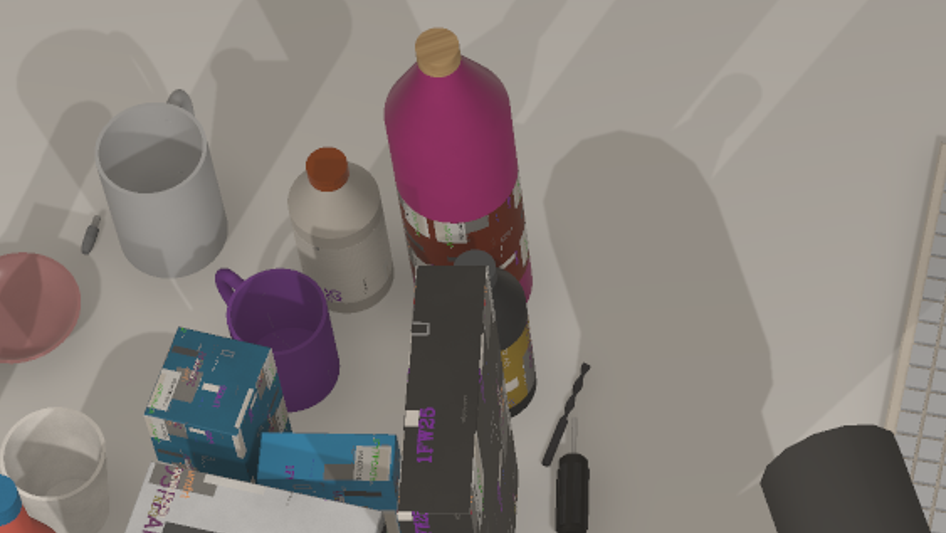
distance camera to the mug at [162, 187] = 292 cm
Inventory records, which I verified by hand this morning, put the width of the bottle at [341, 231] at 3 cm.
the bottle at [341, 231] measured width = 3 cm
